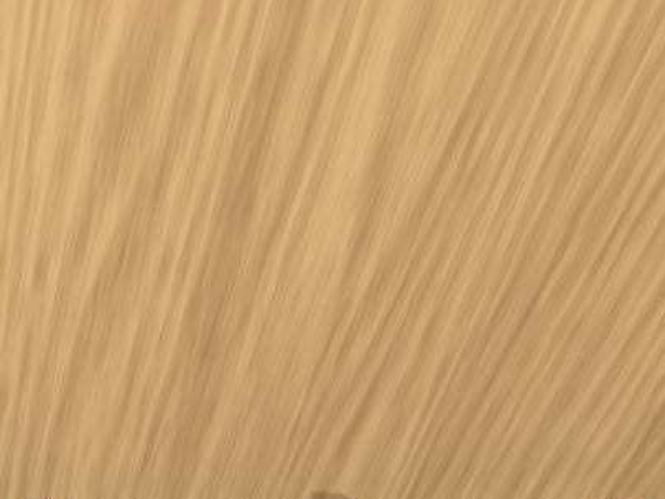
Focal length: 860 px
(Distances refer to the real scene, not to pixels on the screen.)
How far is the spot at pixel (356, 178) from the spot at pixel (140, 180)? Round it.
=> 4 centimetres
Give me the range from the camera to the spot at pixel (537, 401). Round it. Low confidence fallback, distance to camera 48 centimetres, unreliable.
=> 18 centimetres
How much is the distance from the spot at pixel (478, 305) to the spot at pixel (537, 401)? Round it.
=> 3 centimetres
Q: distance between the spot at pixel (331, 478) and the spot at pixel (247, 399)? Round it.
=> 3 centimetres
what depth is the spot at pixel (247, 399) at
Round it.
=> 18 centimetres
